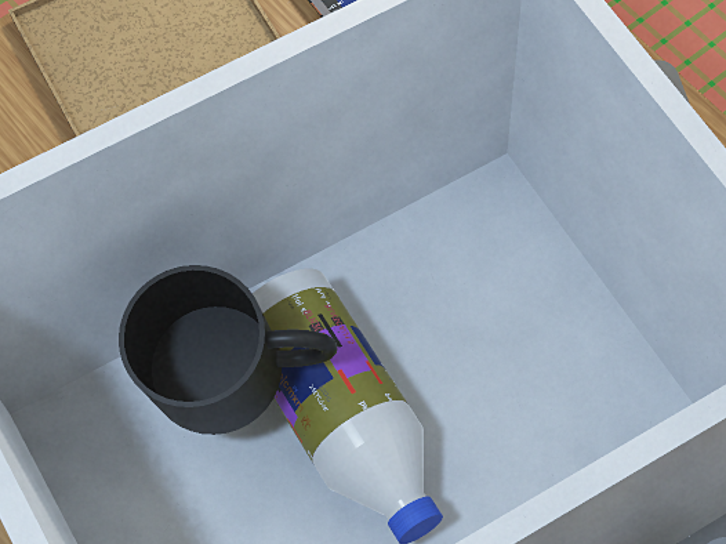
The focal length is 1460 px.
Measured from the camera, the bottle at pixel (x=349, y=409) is 0.849 m away.
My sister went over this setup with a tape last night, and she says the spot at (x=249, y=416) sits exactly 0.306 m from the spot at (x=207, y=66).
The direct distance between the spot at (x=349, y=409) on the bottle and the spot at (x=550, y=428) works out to 0.14 m.
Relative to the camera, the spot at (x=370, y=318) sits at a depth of 0.95 m.
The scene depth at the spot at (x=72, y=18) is 1.071 m.
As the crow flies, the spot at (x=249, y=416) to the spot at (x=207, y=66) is 0.306 m.
